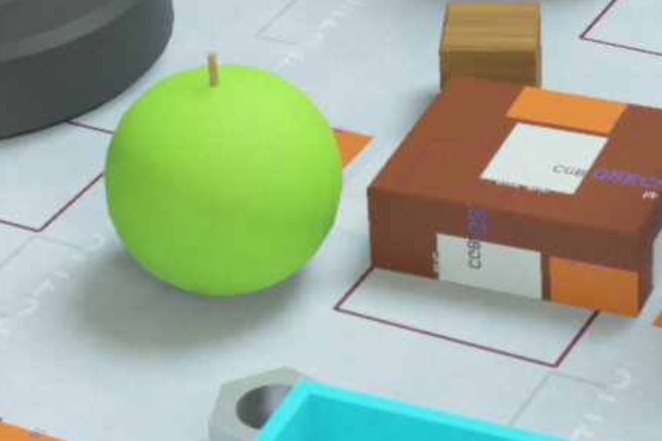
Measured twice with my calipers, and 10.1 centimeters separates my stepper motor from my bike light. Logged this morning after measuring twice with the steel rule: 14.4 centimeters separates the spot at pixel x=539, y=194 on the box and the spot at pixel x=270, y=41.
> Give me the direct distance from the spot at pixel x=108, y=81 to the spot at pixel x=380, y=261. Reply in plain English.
I get 11.2 centimeters.
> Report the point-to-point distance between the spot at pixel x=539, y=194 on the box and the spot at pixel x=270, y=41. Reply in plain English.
Straight line: 14.4 centimeters.
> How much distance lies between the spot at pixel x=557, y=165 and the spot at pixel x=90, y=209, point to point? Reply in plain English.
It comes to 12.4 centimeters.
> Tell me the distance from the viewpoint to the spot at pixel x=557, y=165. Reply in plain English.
It's 66 centimeters away.
